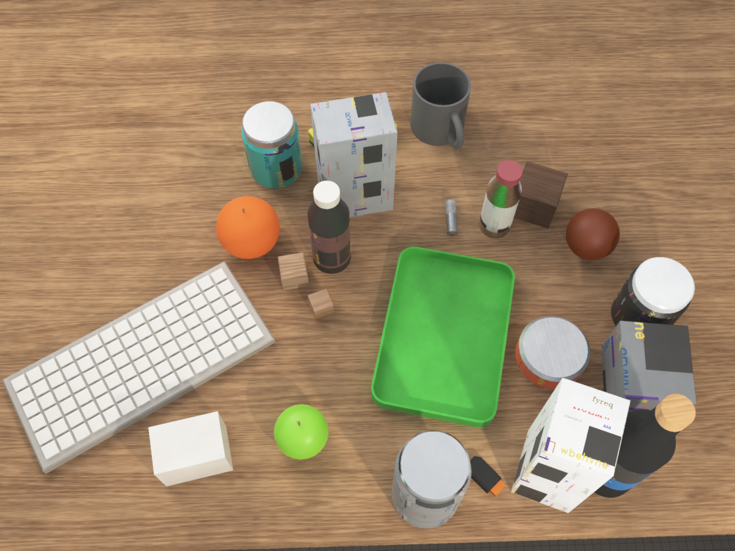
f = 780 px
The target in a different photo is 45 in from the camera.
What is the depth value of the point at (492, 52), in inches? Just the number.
46.8
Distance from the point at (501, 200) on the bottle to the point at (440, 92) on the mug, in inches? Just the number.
9.4
